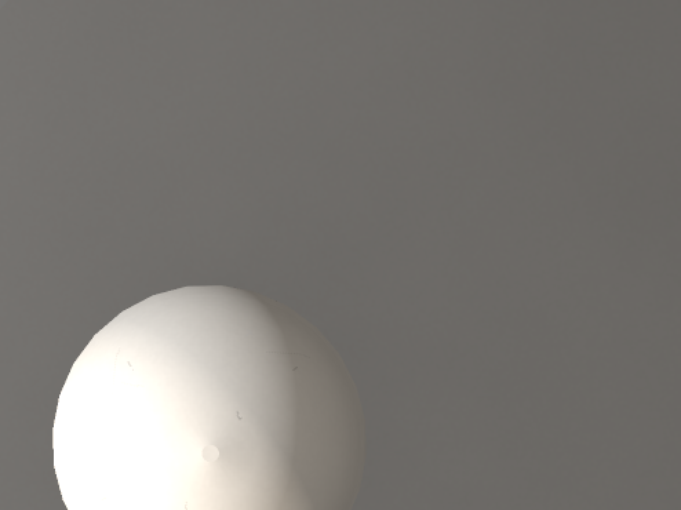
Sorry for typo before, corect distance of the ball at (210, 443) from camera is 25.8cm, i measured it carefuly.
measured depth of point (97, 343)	26.8cm
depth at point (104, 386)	26.3cm
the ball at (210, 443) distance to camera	25.8cm
